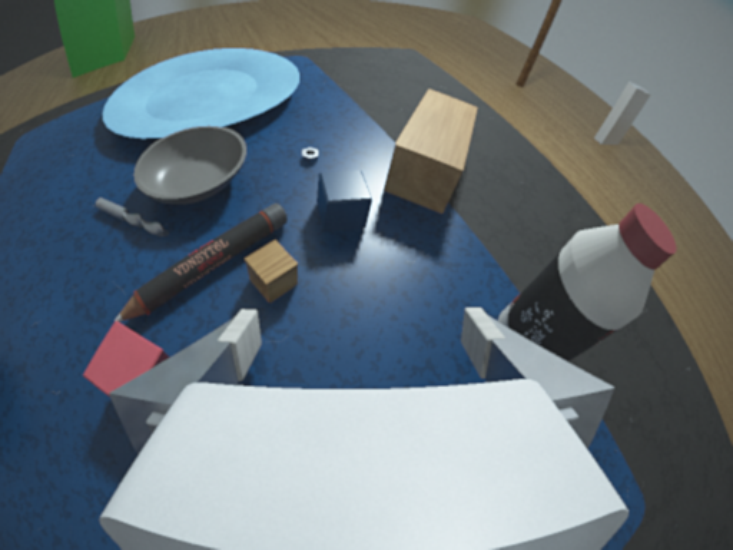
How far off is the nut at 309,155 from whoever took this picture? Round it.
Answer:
Estimated at 28 centimetres.
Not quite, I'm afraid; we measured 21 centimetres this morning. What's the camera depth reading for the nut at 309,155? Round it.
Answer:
I'll go with the given 21 centimetres.
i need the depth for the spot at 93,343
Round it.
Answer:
The camera is 12 centimetres from the spot at 93,343.
